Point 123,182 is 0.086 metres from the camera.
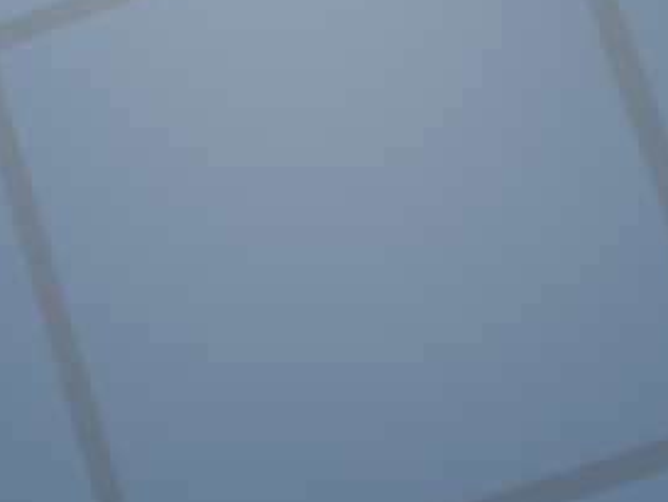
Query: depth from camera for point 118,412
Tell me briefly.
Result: That's 0.084 metres.
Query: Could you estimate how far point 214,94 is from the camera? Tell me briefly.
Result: That's 0.086 metres.
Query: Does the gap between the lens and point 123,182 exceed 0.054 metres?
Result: Yes
